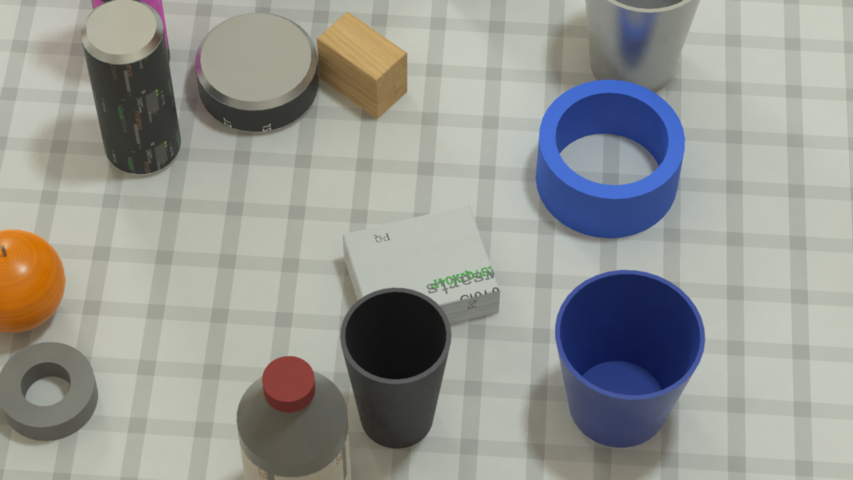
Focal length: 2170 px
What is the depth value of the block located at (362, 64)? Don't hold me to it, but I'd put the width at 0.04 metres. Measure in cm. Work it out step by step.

True size ≈ 7.3 cm
Edges: (320, 34), (403, 94)
Size in the image = √((403 - 320)² + (94 - 34)²) = 102 px
Depth = focal length × true size / size in the image = 2170 × 7.3 / 102 = 155.3 cm
